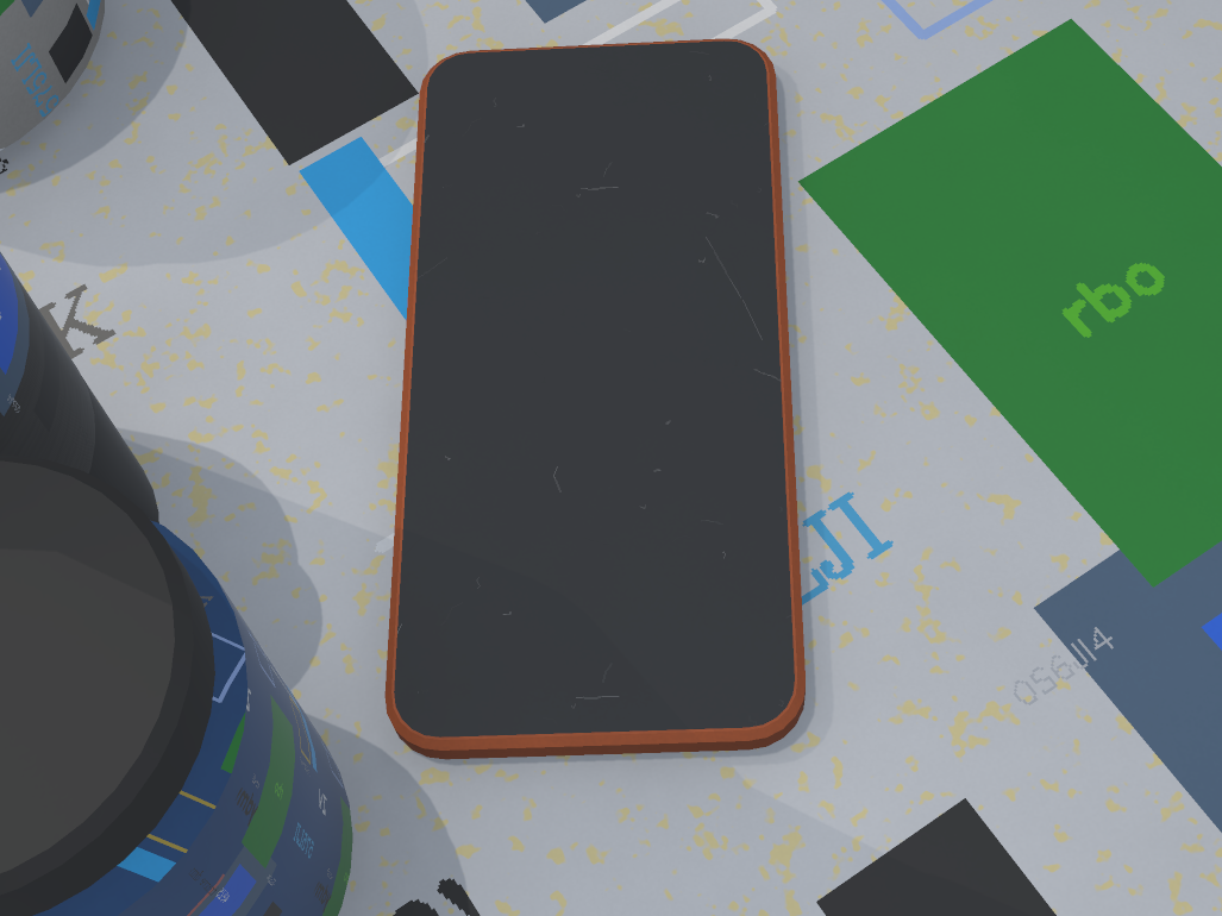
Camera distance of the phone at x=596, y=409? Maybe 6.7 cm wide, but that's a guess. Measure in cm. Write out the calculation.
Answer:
True size: about 7.6 cm
Endpoints: (402, 404), (790, 392)
Size in pixels = sqrt((790 - 402)^2 + (404 - 392)^2) = 388 px
Focal length: about 1940 px
Depth = focal length * true size / size in pixels = 1940 * 7.6 / 388 = 38.0 cm
